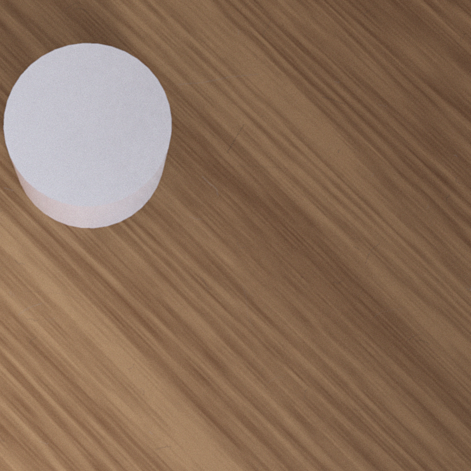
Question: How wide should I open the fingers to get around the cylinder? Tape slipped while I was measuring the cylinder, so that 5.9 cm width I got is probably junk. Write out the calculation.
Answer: Distance: about 34.6 cm
Endpoints: (12, 160), (169, 108)
Size in the image = sqrt((169 - 12)^2 + (160 - 108)^2) = 165 px
Focal length: about 1070 px
Actual size = distance * size in the image / focal length = 34.6 * 165 / 1070 = 5.3 cm
